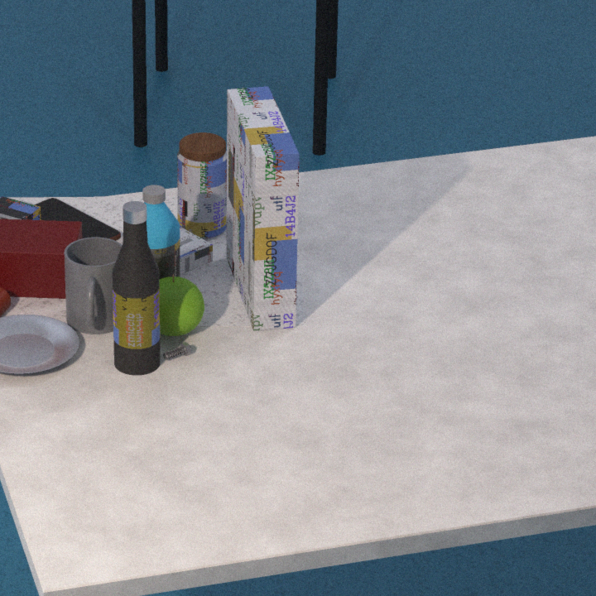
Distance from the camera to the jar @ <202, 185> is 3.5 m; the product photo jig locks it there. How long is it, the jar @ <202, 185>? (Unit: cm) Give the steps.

Depth ≈ 350.0 cm, as given
Edges: (201, 132), (201, 237)
Size in the image = 237 − 132 = 105 px
Focal length ≈ 2480 px
Actual size = depth × size in the image / focal length = 350.0 × 105 / 2480 = 14.8 cm
